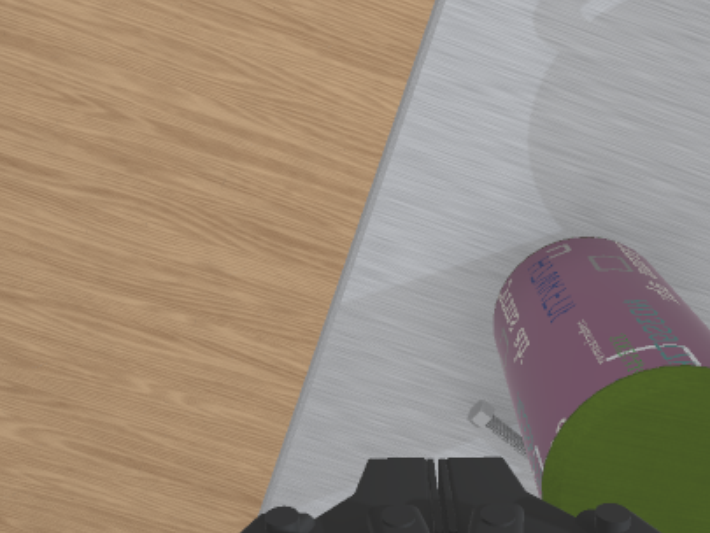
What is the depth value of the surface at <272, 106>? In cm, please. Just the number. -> 117.5
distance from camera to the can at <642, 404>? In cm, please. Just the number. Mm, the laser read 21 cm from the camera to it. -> 21
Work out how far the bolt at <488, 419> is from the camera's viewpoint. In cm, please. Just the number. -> 33.7
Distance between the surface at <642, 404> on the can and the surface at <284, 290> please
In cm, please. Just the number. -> 105.1
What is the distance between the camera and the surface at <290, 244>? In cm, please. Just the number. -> 122.7
